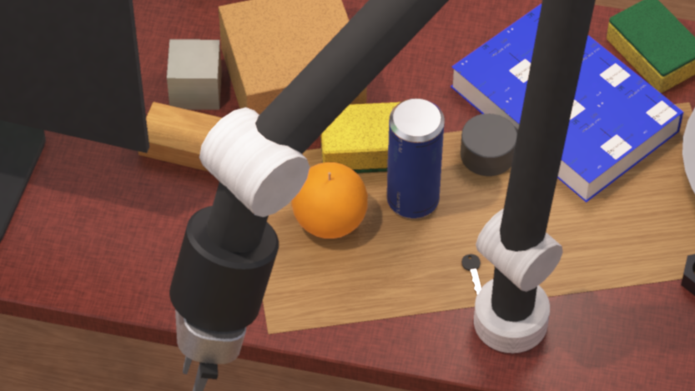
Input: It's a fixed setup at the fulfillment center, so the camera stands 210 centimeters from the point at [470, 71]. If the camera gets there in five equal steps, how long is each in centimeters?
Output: 42 centimeters
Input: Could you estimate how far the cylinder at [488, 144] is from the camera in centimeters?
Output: 205 centimeters
